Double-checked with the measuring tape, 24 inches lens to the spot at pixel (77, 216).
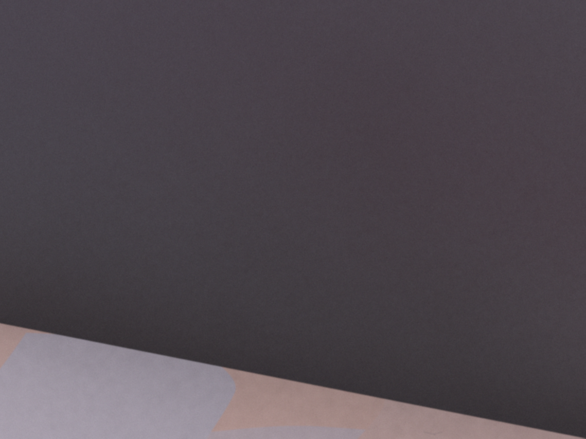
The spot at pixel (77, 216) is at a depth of 24 inches.
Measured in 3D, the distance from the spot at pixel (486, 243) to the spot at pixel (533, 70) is 2 inches.
